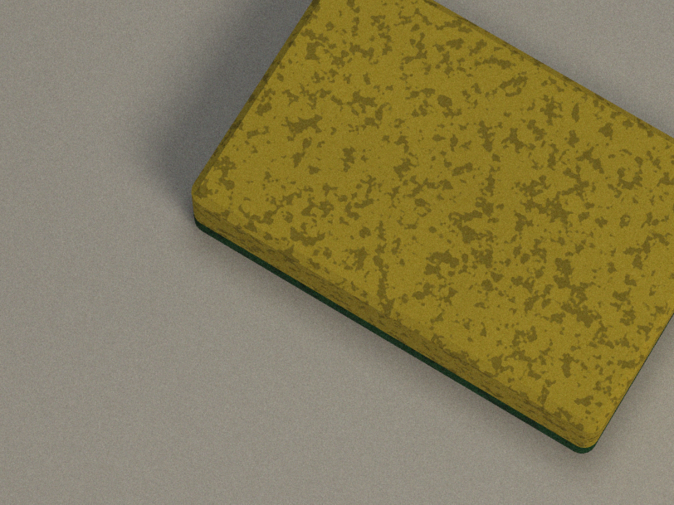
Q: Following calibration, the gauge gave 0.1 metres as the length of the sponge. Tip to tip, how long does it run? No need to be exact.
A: 0.1 metres
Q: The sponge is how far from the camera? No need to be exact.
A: 0.67 metres
